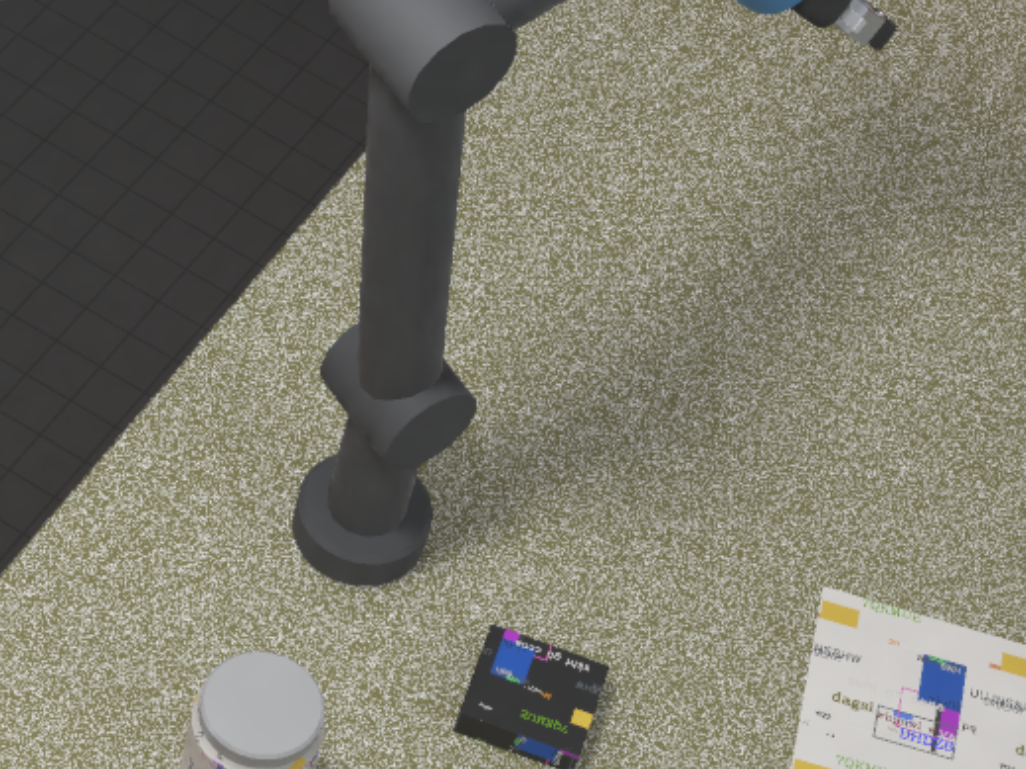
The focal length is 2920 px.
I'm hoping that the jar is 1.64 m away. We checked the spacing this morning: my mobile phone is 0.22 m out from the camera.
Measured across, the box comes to 0.08 m.
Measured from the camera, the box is 1.86 m away.
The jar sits 1.69 m from the camera.
